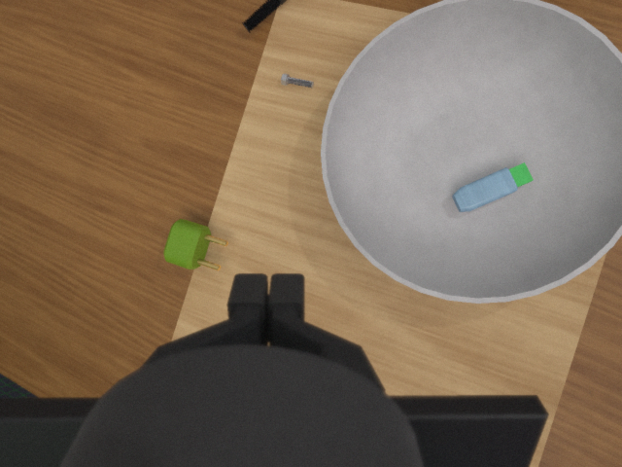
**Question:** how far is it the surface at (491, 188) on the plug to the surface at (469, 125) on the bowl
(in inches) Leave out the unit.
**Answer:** 2

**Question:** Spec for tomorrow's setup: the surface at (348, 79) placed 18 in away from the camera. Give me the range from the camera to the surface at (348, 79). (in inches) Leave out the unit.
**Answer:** 10.7

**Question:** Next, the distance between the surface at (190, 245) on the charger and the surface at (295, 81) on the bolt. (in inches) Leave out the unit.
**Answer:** 5.8

